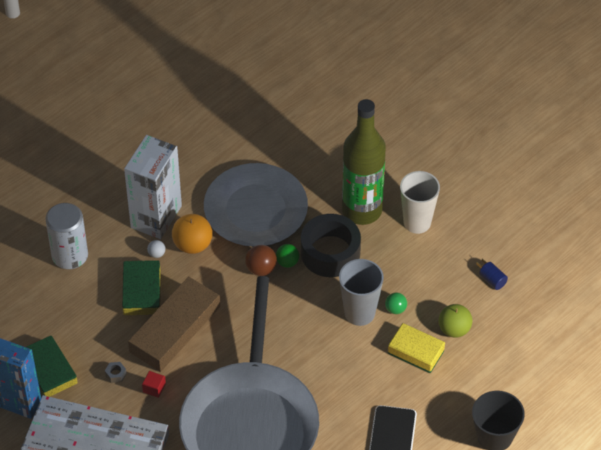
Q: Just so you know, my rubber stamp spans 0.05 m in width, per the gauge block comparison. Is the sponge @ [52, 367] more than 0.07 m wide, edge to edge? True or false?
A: False
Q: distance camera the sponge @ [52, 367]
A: Maybe 3.67 m.
